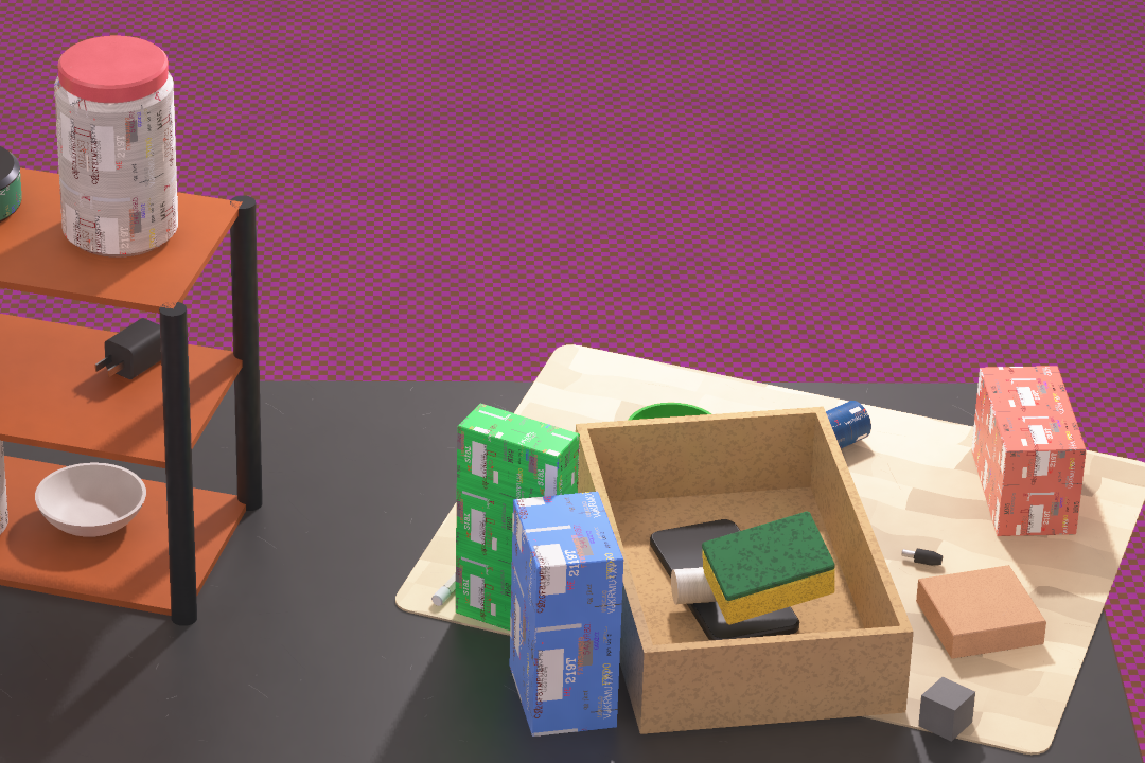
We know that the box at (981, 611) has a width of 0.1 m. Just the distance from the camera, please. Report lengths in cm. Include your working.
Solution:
True size ≈ 10.0 cm (given)
Edges: (927, 619), (1033, 603)
Size in the image = sqrt((1033 - 927)^2 + (619 - 603)^2) = 107 px
Focal length ≈ 3800 px
Distance from the camera = focal length * true size / size in the image = 3800 * 10.0 / 107 = 355.1 cm
